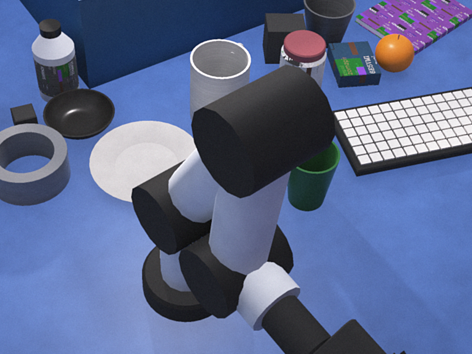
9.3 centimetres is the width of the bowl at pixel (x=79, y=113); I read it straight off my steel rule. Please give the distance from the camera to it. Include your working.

True span = 9.3 cm (given)
Endpoints: (43, 114), (114, 114)
Apparent span = 114 - 43 = 71 px
Focal length ≈ 790 px
Distance = focal length × true span / apparent span = 790 × 9.3 / 71 = 103.5 cm
